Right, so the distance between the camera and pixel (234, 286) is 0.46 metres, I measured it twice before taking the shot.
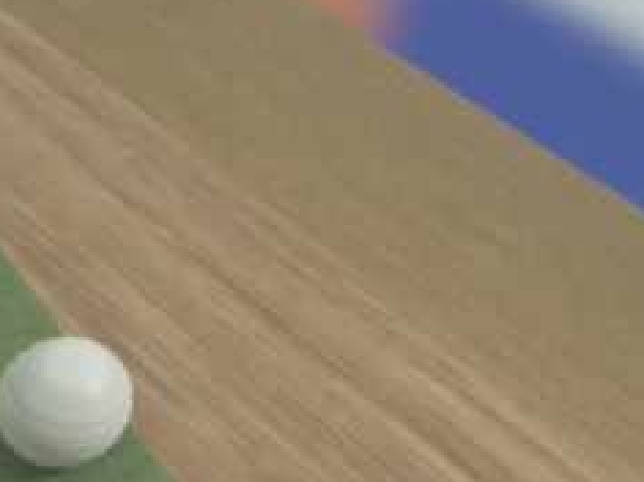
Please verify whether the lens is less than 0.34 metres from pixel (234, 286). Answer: No
